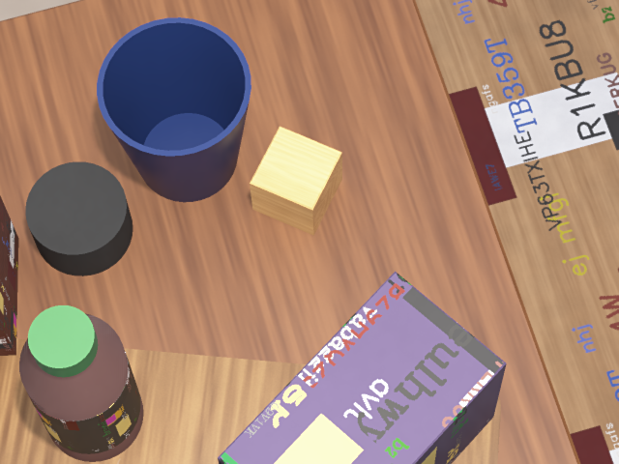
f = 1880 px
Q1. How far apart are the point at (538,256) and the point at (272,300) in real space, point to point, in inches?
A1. 37.7 inches.

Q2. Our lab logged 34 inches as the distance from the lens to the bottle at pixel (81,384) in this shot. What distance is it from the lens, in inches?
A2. 34 inches.

